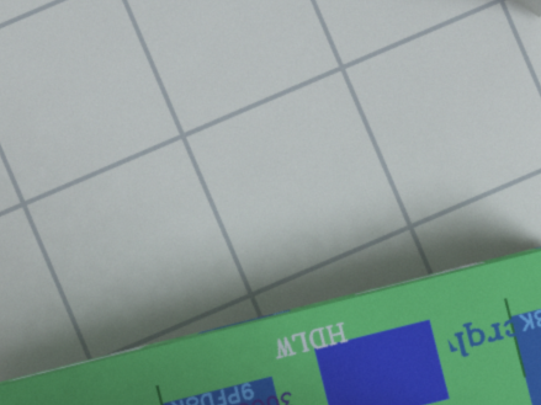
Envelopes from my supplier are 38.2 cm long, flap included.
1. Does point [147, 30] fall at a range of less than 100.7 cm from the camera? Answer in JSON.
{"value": true}
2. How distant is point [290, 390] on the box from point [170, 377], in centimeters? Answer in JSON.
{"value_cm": 3.7}
